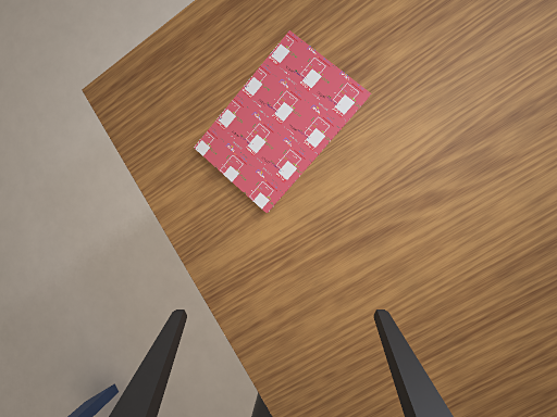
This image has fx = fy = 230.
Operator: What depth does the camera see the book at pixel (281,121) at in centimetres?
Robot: 34.8 centimetres, roughly.
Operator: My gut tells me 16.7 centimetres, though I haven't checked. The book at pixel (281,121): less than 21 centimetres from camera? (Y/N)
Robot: N
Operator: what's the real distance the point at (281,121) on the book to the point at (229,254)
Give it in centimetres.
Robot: Somewhere around 22.4 centimetres.
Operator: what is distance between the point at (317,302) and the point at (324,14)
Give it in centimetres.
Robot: Around 44.1 centimetres.
